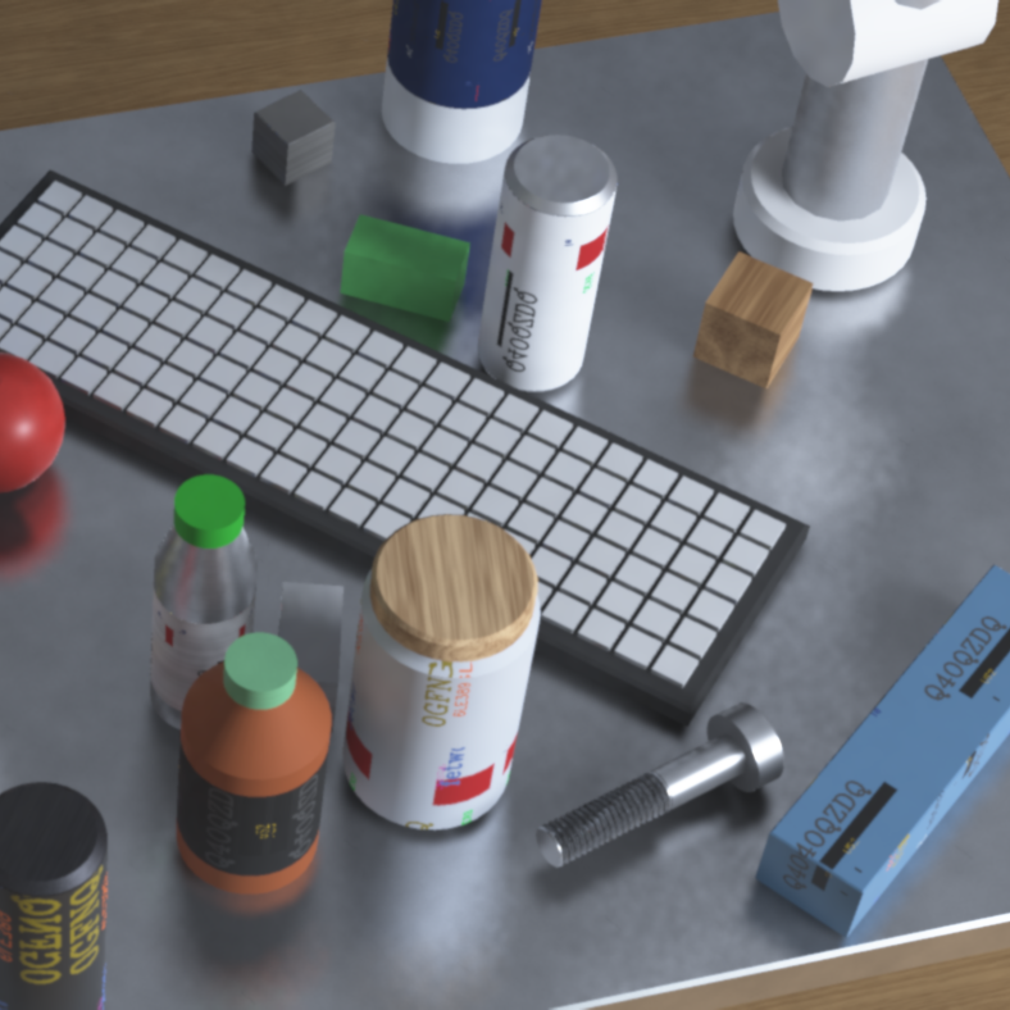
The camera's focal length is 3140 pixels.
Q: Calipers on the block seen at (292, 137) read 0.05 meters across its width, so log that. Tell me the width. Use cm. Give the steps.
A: Physical size ≈ 5.0 cm (given)
No estimate is needed, so the answer is 5.0 cm.
